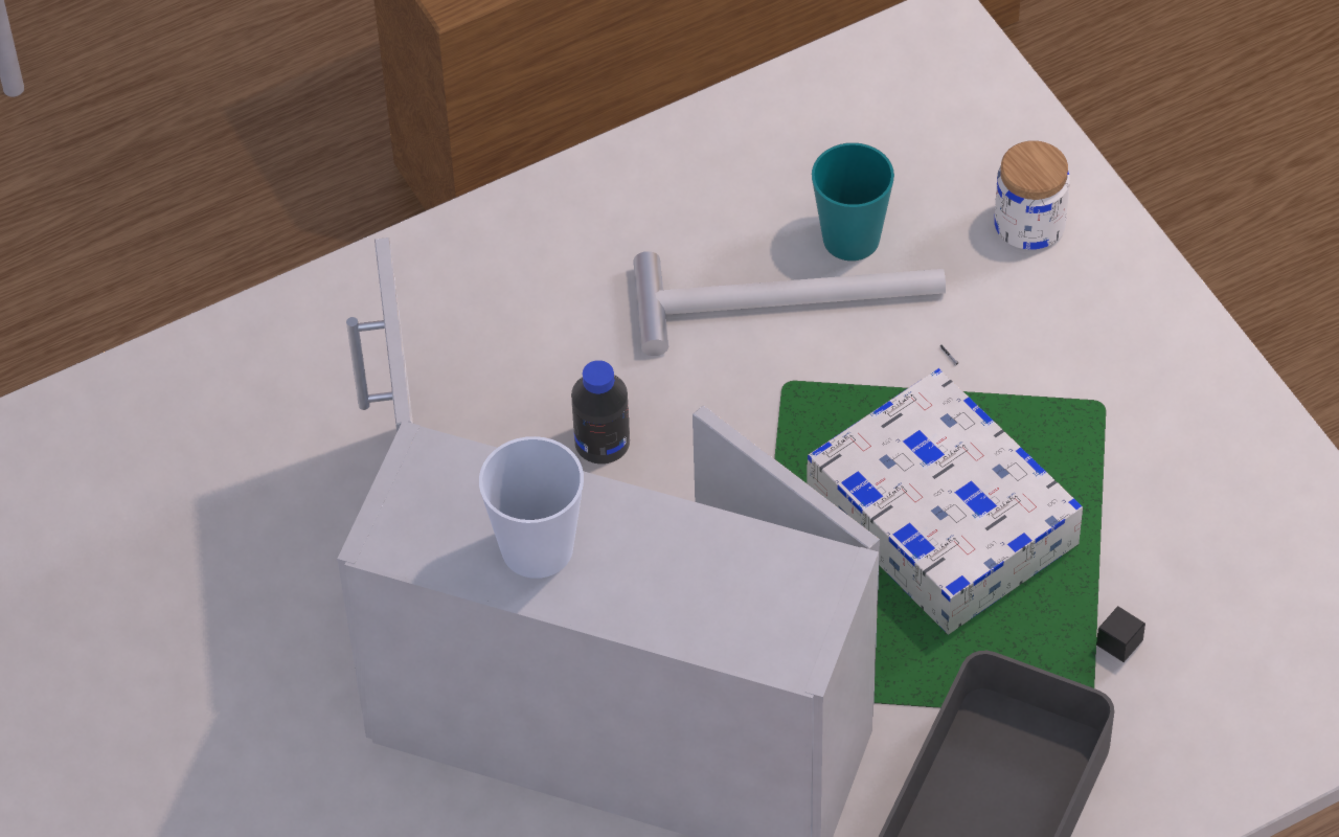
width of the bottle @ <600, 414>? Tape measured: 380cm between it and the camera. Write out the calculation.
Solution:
Depth: about 380.0 cm (your figure)
Edges: (572, 414), (627, 410)
Size in the image = sqrt((627 - 572)^2 + (414 - 410)^2) = 55 px
Focal length: about 4040 px
True size = depth * size in the image / focal length = 380.0 * 55 / 4040 = 5.2 cm
